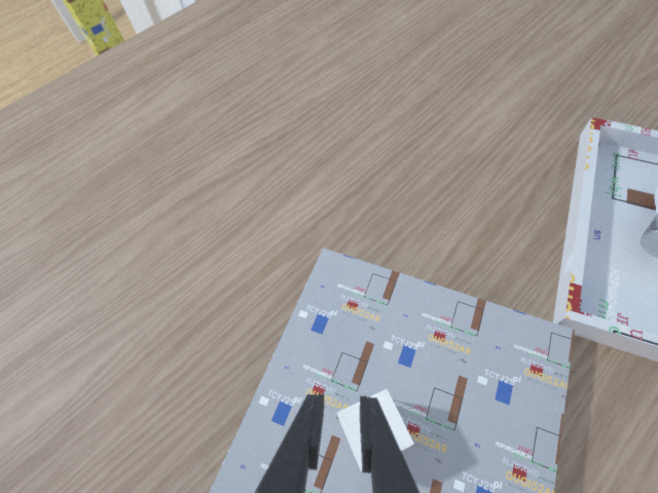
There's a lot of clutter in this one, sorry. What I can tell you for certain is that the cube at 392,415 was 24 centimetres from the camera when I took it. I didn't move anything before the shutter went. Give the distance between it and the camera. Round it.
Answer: 24 centimetres
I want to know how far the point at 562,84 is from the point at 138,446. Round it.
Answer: 51 centimetres
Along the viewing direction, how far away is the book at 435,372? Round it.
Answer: 28 centimetres
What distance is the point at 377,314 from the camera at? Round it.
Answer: 30 centimetres
